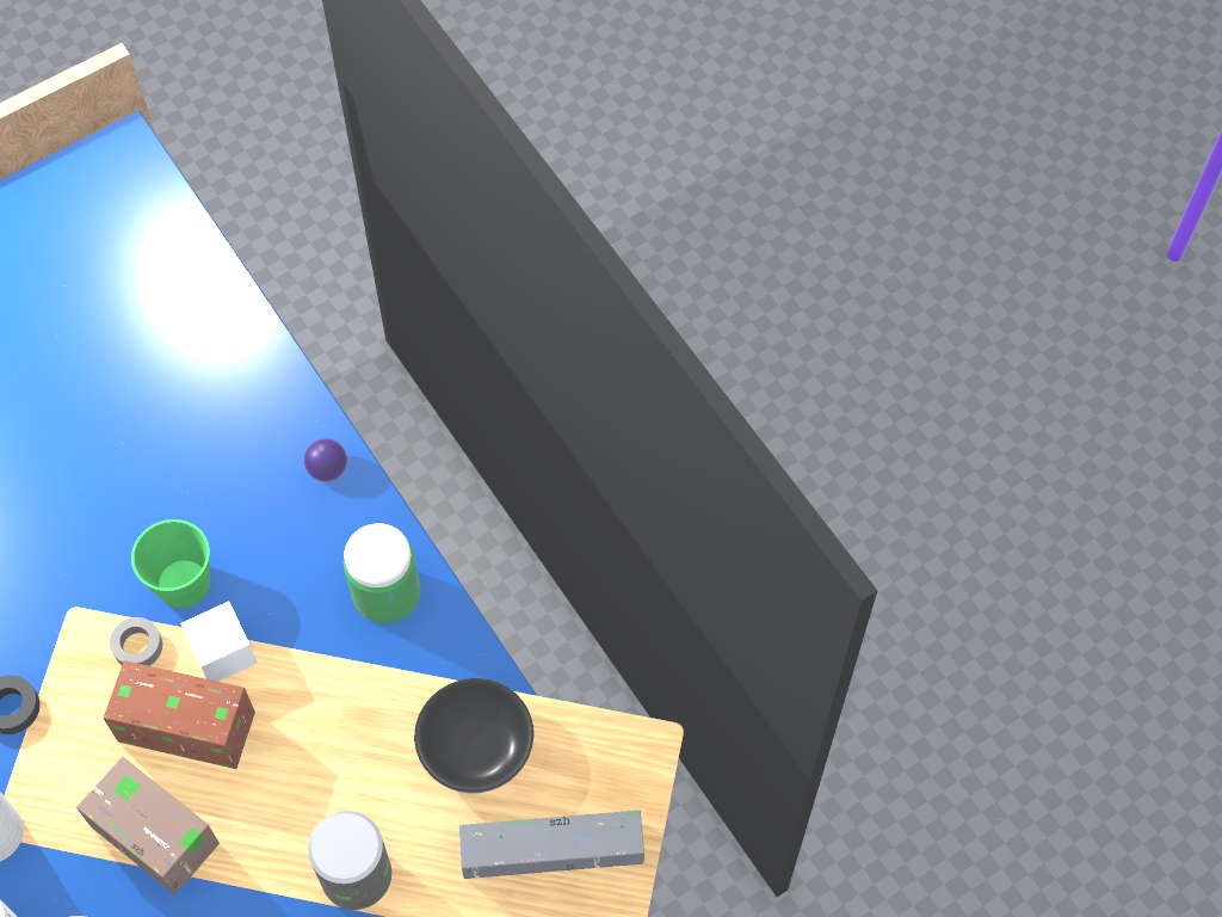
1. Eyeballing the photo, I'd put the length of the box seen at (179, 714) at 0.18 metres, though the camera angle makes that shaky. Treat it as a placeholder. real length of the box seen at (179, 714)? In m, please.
0.15 metres
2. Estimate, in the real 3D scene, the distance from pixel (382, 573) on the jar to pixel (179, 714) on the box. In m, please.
0.25 metres
